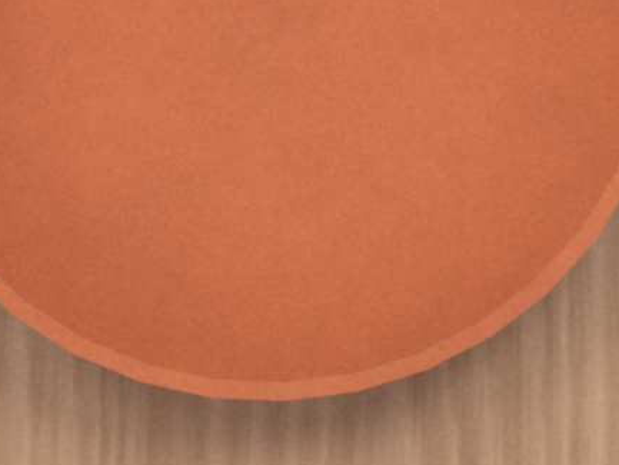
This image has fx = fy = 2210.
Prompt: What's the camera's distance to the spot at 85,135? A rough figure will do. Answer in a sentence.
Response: The z-distance from the camera to the spot at 85,135 is 0.39 m.

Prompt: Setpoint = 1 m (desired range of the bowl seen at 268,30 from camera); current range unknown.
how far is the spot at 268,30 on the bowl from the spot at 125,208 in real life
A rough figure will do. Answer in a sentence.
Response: The Euclidean distance from the spot at 268,30 on the bowl to the spot at 125,208 measures 0.04 m.

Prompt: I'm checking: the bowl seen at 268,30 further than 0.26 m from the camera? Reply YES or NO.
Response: YES.

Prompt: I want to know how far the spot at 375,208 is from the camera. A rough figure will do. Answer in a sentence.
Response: In camera coordinates, the spot at 375,208 has a depth of 0.39 m.

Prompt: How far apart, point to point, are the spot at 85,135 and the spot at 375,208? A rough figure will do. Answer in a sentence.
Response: The Euclidean distance from the spot at 85,135 to the spot at 375,208 measures 0.05 m.

